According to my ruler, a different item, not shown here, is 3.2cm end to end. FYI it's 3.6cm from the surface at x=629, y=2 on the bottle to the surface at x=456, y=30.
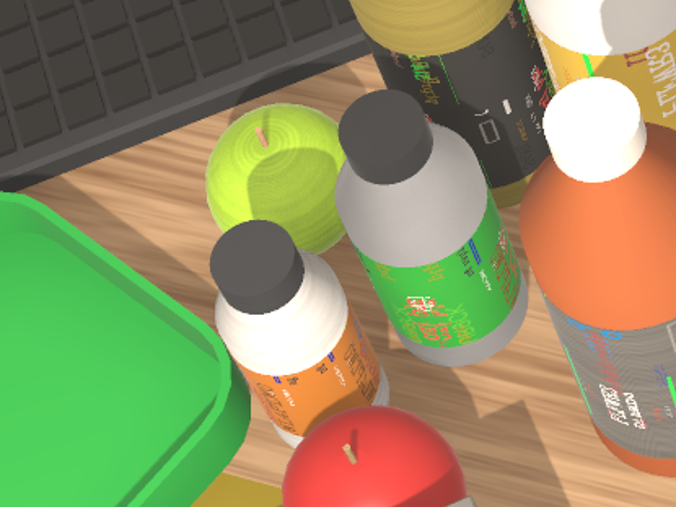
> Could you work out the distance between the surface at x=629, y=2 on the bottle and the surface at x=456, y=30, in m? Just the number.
0.036
